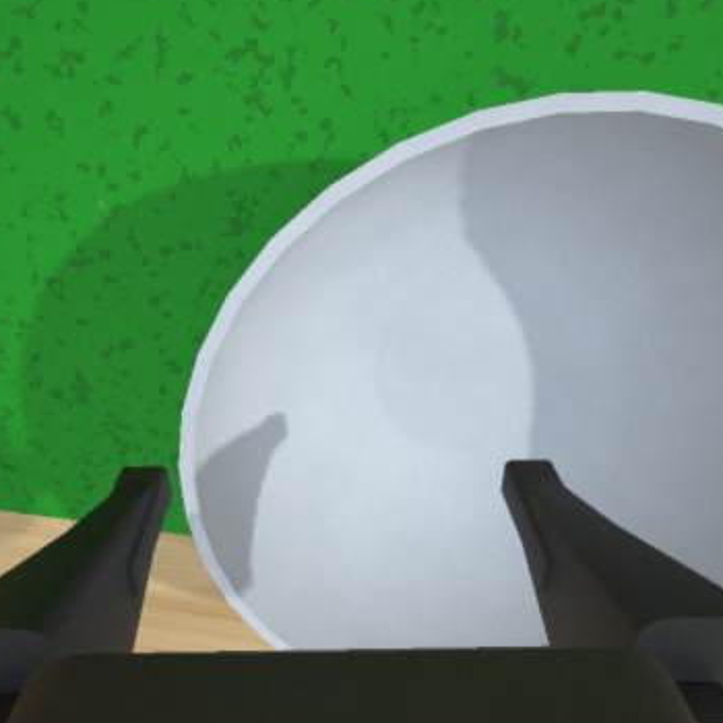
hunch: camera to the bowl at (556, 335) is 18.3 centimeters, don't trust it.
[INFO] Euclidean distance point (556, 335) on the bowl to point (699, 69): 7.7 centimeters
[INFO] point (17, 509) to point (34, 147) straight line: 12.4 centimeters
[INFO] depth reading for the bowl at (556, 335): 18.5 centimeters
